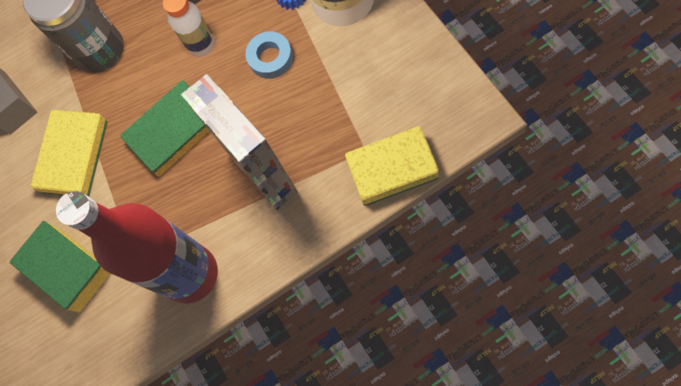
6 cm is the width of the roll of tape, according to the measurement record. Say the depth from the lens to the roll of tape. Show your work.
Physical size = 6.0 cm (as stated)
Opposite edges: (249, 65), (289, 45)
Size in pixels = sqrt((289 - 249)^2 + (65 - 45)^2) = 45 px
Focal length ≈ 700 px
Depth = focal length * physical size / size in pixels = 700 * 6.0 / 45 = 93.3 cm
